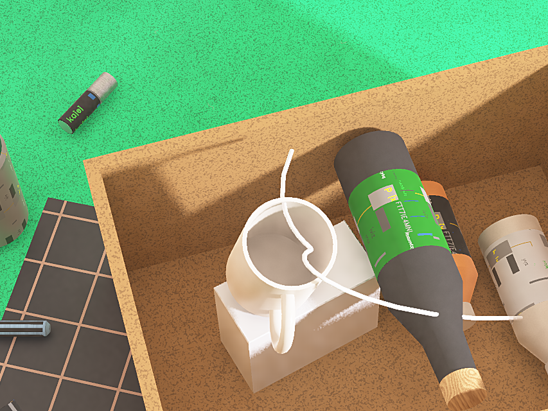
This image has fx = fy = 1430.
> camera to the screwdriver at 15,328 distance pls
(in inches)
46.8 inches
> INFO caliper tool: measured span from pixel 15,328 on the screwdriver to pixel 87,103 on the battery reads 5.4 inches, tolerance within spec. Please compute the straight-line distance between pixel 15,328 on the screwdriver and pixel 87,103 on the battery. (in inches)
5.4 inches
